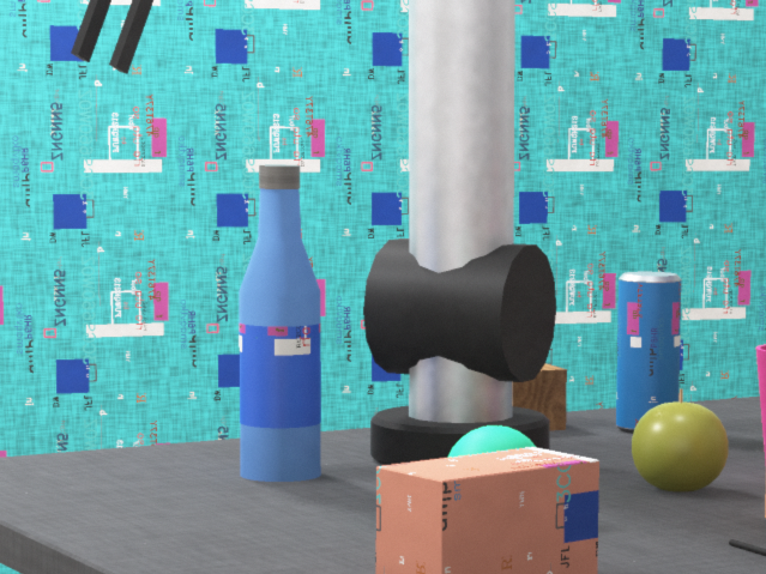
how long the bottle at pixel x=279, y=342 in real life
0.23 m, roughly.
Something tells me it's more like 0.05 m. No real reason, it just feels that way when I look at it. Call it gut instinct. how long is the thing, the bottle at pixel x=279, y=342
around 0.23 m
